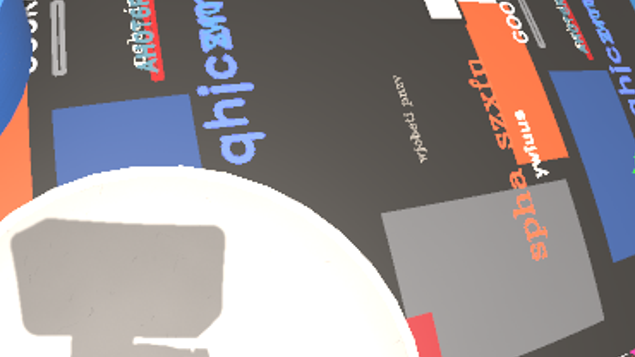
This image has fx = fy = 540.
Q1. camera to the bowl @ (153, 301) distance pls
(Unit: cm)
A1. 16.3 cm

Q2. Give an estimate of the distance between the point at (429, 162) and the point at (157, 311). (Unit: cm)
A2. 12.2 cm

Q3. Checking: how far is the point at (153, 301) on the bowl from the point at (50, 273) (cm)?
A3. 3.5 cm

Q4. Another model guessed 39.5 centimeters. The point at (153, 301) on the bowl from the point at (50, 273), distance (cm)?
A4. 3.5 cm

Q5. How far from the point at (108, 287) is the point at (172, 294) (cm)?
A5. 2.1 cm

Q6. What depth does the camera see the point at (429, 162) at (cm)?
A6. 21.8 cm

